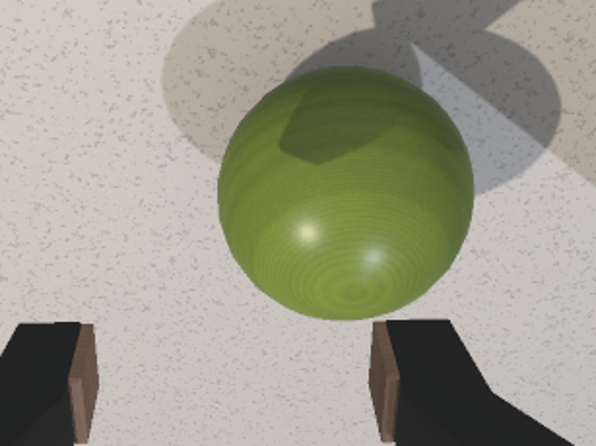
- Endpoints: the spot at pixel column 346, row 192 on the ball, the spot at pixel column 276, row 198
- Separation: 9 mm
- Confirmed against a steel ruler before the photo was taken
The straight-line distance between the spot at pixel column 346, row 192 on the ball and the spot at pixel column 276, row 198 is 9 mm.
